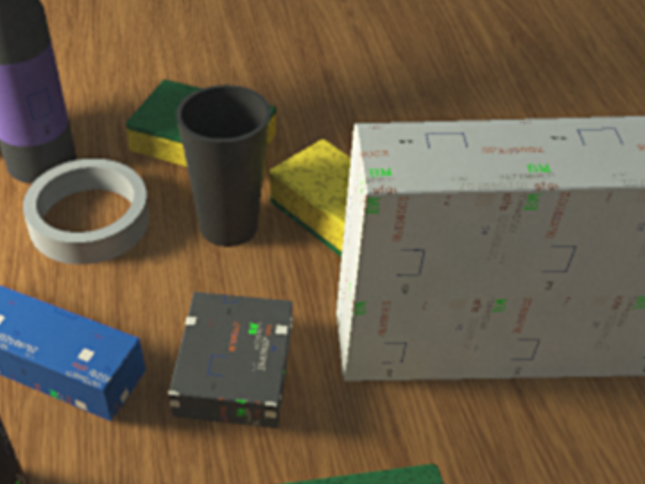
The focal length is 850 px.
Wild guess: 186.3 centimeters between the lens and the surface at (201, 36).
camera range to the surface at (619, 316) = 53.4 centimeters
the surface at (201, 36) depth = 85.3 centimeters
